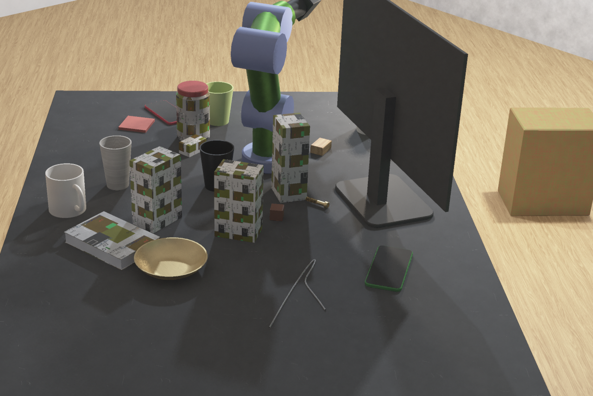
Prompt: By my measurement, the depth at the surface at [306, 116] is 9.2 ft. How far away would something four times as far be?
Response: 36.8 ft

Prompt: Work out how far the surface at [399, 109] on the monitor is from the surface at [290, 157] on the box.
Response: 0.9 ft

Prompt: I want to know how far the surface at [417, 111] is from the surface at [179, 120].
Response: 2.4 ft

